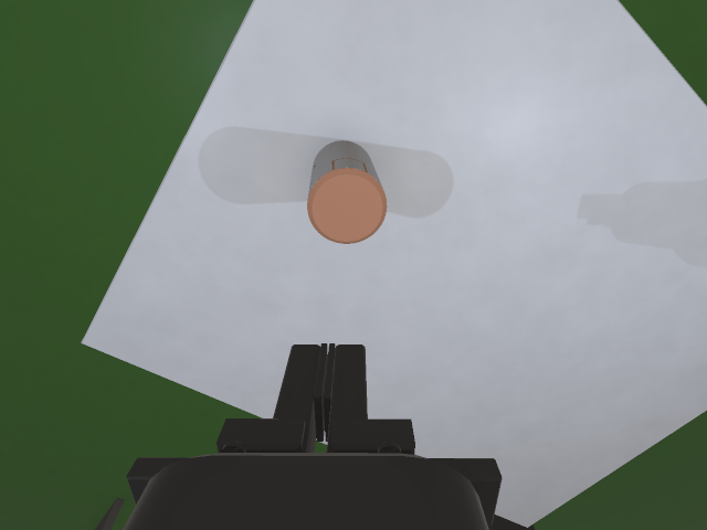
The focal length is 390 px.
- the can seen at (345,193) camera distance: 0.309 m
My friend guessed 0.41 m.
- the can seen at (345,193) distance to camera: 0.309 m
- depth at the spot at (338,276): 0.486 m
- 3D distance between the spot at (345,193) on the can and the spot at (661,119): 0.368 m
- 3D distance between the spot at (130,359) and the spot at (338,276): 0.312 m
